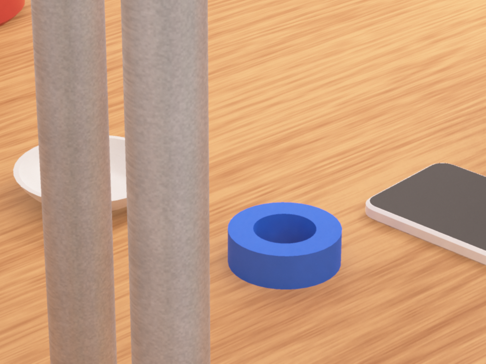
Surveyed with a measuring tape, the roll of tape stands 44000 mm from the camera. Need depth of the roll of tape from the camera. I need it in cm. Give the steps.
44000 mm can't be right, so I'll go by the picture.
Physical size ≈ 5.7 cm
Endpoints: (227, 245), (341, 245)
Size in the image = 341 - 227 = 114 px
Focal length ≈ 1820 px
Distance from the camera = focal length * physical size / size in the image = 1820 * 5.7 / 114 = 91.0 cm
